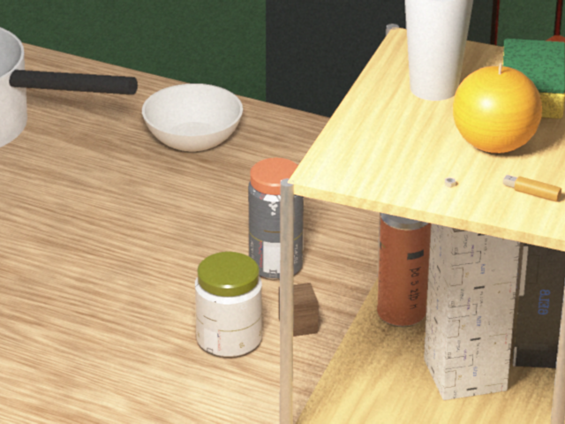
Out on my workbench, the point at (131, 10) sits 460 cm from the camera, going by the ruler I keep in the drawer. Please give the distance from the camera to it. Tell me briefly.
The point at (131, 10) has a depth from the camera of 460 cm.

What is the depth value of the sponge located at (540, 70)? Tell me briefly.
In camera coordinates, the sponge located at (540, 70) has a depth of 188 cm.

